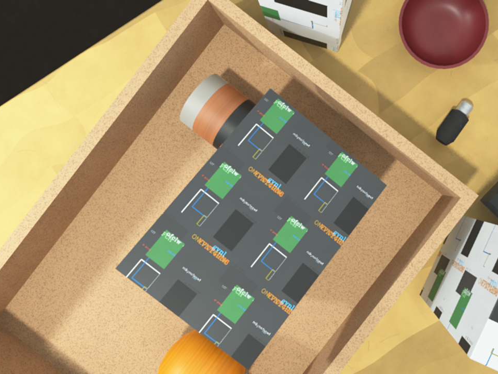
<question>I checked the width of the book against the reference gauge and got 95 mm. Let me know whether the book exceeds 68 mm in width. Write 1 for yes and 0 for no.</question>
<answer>1</answer>
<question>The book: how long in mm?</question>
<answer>139</answer>
